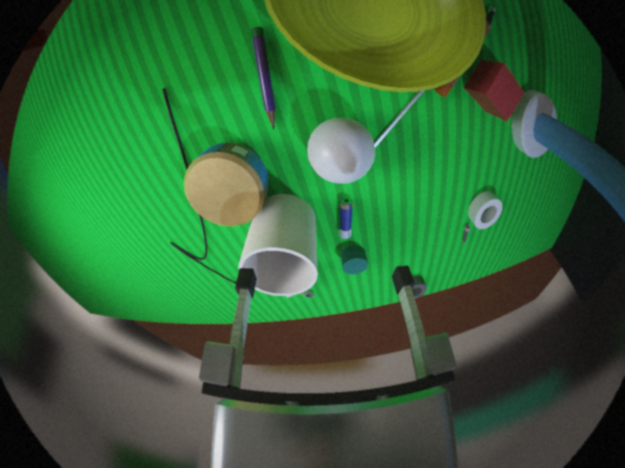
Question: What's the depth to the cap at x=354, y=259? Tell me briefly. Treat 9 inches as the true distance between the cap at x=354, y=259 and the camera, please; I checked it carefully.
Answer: Measured from the camera, the cap at x=354, y=259 is 9 inches away.

